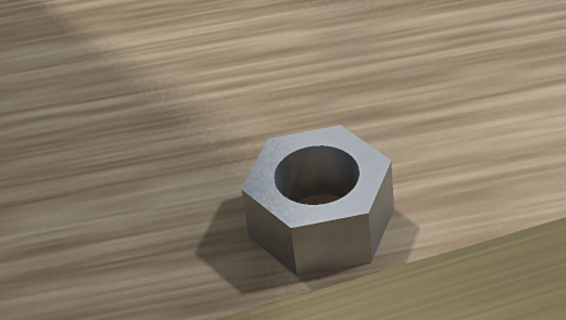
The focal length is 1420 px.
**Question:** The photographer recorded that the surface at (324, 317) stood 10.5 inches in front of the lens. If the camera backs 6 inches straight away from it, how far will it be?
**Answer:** 16.5 inches

